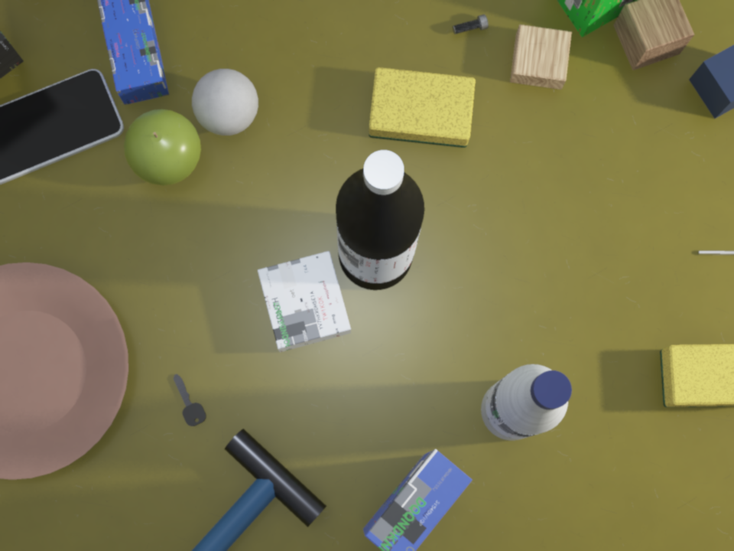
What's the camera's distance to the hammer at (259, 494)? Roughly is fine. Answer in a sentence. The hammer at (259, 494) sits about 1.05 metres away.
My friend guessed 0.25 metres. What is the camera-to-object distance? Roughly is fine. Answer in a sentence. That's 1.05 metres.
